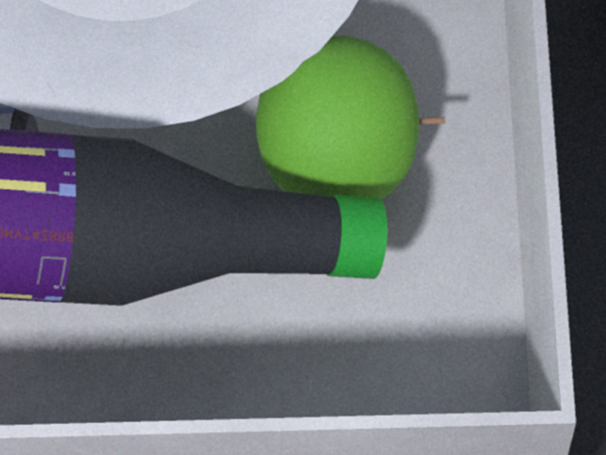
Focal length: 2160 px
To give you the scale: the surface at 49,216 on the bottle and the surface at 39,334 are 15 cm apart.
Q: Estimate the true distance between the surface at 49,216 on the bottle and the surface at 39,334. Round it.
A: 15 cm
